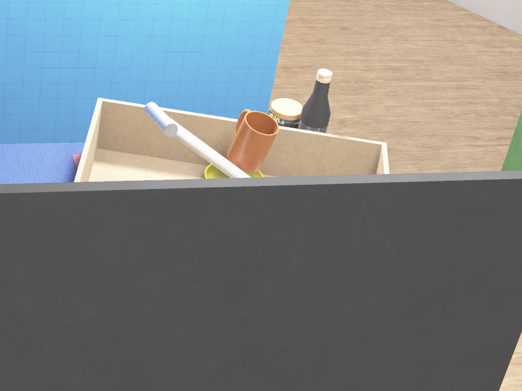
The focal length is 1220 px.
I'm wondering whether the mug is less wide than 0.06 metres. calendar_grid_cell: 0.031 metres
No.
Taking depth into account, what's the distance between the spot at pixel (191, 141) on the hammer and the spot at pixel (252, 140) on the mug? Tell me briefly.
Roughly 0.13 metres in a straight line.
